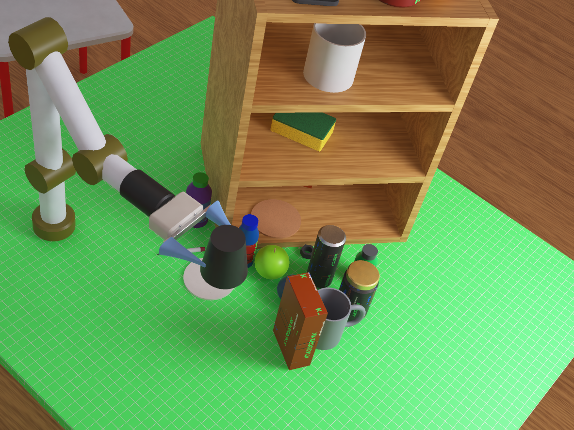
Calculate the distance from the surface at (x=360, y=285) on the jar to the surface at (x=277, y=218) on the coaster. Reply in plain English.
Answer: Straight-line distance, the surface at (x=360, y=285) on the jar to the surface at (x=277, y=218) on the coaster: 28 cm.
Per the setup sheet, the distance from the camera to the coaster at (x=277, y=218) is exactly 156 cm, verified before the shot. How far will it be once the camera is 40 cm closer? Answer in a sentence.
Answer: That would be 116 cm.
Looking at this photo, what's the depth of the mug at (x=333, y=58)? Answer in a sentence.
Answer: The camera sees the mug at (x=333, y=58) at a depth of 126 cm.
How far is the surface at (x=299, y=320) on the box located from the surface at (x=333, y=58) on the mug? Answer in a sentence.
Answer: A straight line from the surface at (x=299, y=320) on the box to the surface at (x=333, y=58) on the mug would be 41 cm long.
